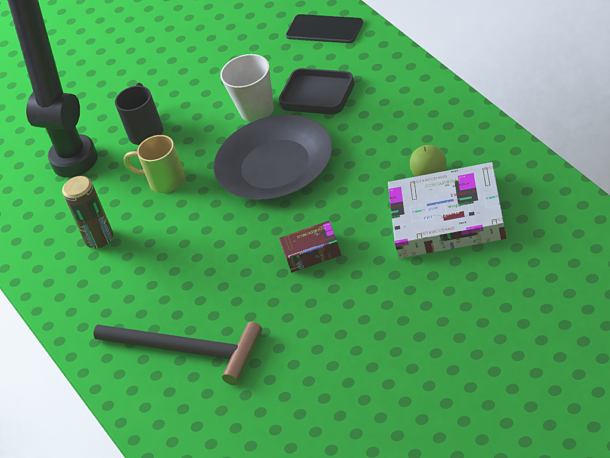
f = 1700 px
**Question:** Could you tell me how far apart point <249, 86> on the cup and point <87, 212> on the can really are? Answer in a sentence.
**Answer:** A straight line from point <249, 86> on the cup to point <87, 212> on the can would be 0.38 metres long.

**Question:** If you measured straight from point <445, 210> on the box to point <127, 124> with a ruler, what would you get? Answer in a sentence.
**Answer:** The 3D distance between point <445, 210> on the box and point <127, 124> comes to 0.66 metres.

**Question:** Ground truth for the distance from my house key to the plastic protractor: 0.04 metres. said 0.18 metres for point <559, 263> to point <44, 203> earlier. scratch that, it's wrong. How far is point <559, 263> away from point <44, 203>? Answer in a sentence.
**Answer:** A straight line from point <559, 263> to point <44, 203> would be 0.96 metres long.

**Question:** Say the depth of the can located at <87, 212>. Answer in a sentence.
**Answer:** The camera sees the can located at <87, 212> at a depth of 2.92 metres.

